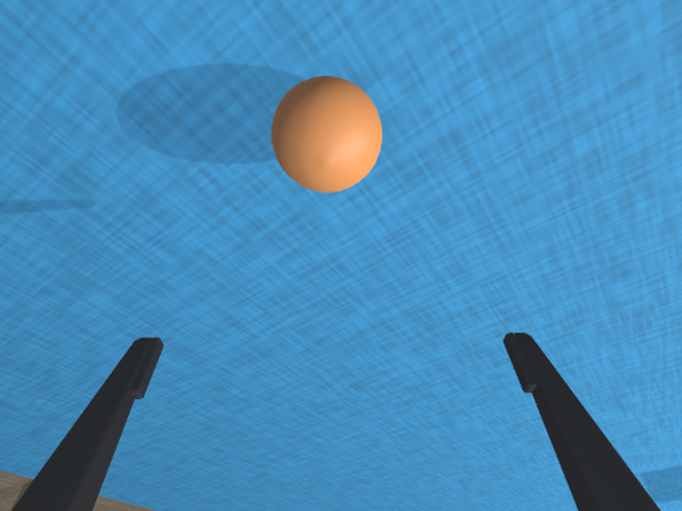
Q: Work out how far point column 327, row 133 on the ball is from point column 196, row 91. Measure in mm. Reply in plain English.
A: From point column 327, row 133 on the ball to point column 196, row 91 it is 63 mm.
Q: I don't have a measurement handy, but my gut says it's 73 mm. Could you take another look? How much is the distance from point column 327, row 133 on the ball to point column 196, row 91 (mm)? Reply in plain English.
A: In the real scene, point column 327, row 133 on the ball and point column 196, row 91 are separated by 63 mm, point to point.
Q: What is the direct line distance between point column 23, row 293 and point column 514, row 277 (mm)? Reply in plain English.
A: The Euclidean distance from point column 23, row 293 to point column 514, row 277 measures 284 mm.
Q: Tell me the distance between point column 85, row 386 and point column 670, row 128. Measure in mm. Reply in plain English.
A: Taking depth into account, point column 85, row 386 and point column 670, row 128 are 389 mm apart.
